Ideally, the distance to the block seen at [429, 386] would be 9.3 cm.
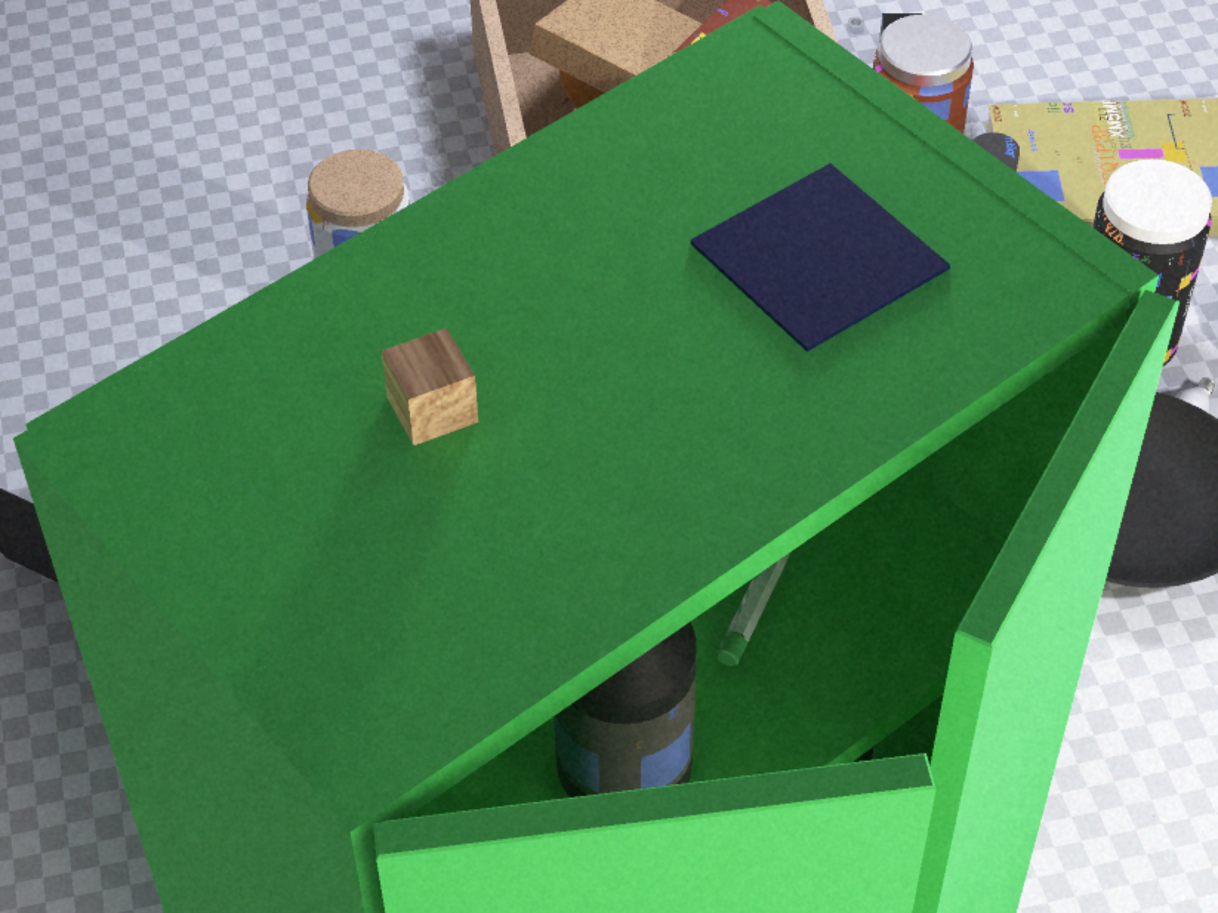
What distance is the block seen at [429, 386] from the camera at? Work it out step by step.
True size ≈ 3.4 cm
Opposite edges: (389, 401), (472, 371)
Size in pixels = √((472 − 389)² + (401 − 371)²) = 88 px
Focal length ≈ 2320 px
Distance = focal length × true size / size in pixels = 2320 × 3.4 / 88 = 89.6 cm
